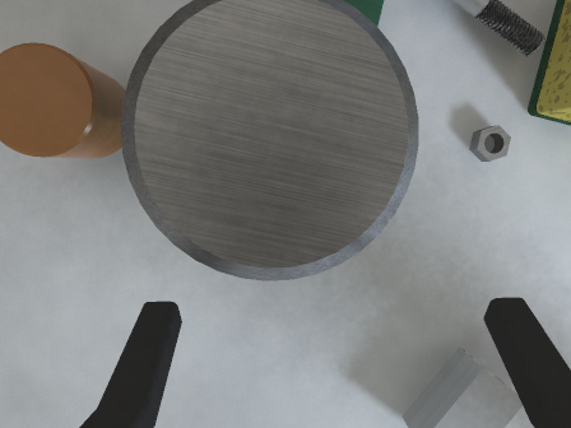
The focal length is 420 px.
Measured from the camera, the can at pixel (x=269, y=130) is 8.8 cm away.
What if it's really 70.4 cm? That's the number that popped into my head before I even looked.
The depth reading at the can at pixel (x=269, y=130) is 8.8 cm.
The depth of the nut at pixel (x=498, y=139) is 21.1 cm.
